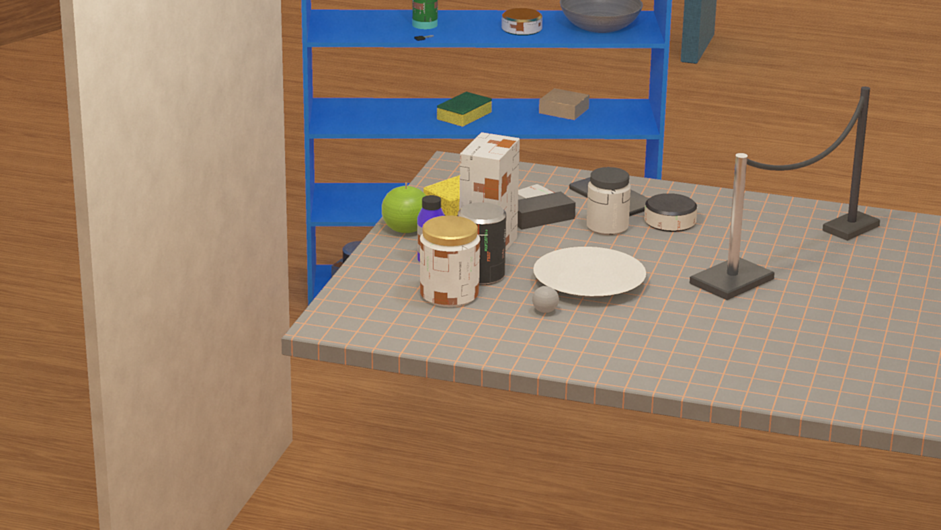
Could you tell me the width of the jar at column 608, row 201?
The physical width of the jar at column 608, row 201 comes out to 0.07 metres.
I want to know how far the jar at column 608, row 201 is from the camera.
Seen from the camera, the jar at column 608, row 201 lies at a depth of 3.29 metres.
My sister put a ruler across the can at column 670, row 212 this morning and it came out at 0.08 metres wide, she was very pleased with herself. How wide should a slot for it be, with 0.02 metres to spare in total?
That comes to 0.1 metres.
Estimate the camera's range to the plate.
The camera is separated from the plate by 3.05 metres.
